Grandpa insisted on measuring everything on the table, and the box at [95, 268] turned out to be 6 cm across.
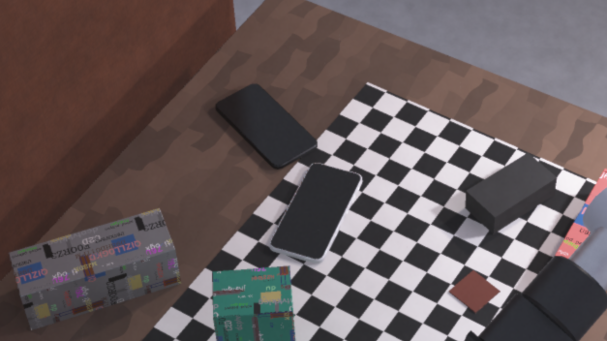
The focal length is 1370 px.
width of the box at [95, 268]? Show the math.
True size ≈ 6.0 cm (your figure)
So the width is 6.0 cm.
